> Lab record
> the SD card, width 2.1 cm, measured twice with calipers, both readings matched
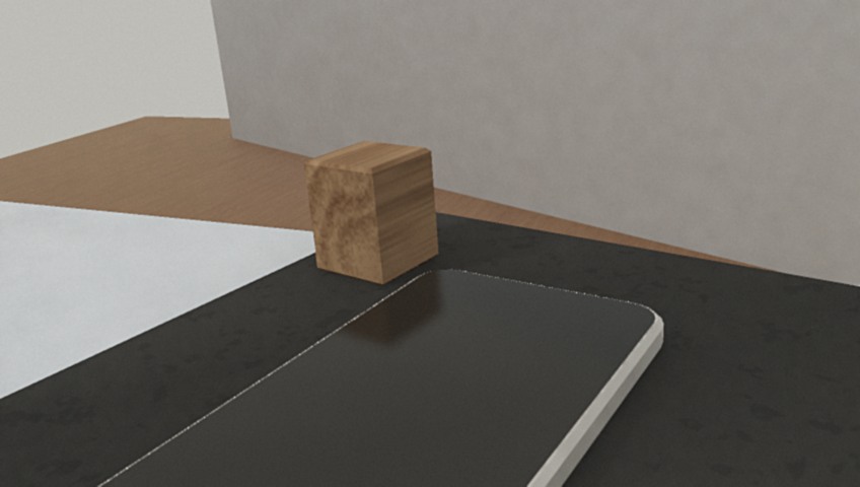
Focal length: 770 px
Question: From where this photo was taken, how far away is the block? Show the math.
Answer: Actual span ≈ 4.1 cm
Endpoints: (312, 217), (434, 209)
Span in pixels = √((434 - 312)² + (217 - 209)²) = 122 px
Distance = focal length · actual span / span in pixels = 770 · 4.1 / 122 = 25.9 cm
